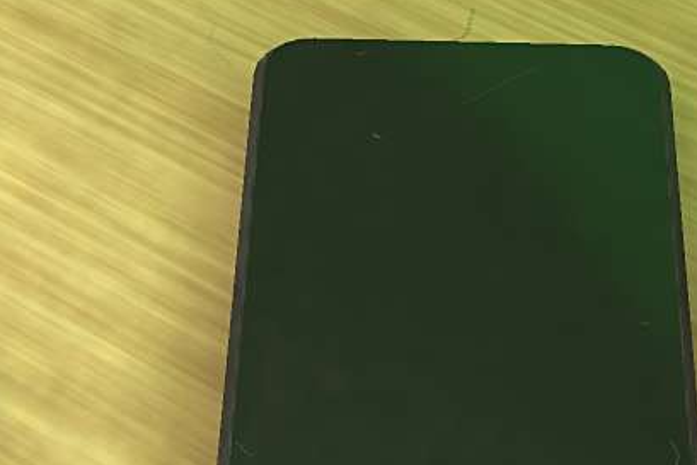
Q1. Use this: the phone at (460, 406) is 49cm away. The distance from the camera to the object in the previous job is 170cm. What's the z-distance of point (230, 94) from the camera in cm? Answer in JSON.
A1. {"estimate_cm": 57.4}

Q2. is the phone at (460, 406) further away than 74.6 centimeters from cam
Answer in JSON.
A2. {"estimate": false}

